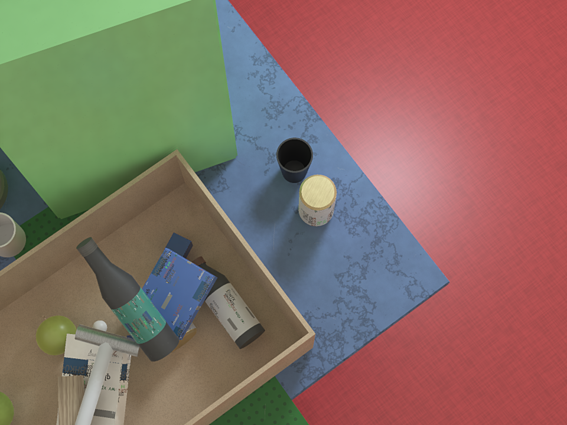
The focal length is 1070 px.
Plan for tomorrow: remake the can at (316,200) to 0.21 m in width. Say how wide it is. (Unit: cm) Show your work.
Distance from the camera ≈ 187.4 cm
Endpoints: (298, 199), (334, 201)
Size in pixels = √((334 − 298)² + (201 − 199)²) = 36 px
True size = distance from the camera × size in pixels ÷ focal length = 187.4 × 36 ÷ 1070 = 6.3 cm
